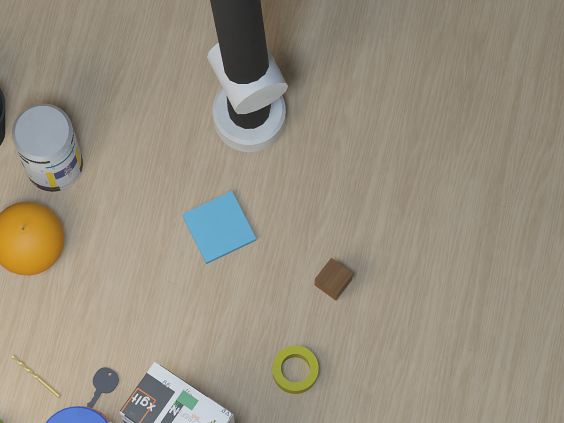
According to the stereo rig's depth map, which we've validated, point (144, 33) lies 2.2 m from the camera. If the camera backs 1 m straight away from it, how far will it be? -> 3.2 m
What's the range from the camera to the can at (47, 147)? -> 2.04 m
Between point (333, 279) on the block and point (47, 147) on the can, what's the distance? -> 0.33 m
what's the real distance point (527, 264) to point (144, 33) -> 0.5 m
